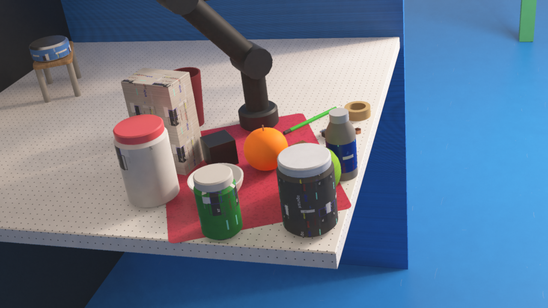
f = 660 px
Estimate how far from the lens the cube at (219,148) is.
1.113 metres

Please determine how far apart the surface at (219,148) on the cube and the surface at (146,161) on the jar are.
0.152 metres

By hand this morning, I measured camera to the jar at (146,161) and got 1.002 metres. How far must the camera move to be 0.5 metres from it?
0.502 metres

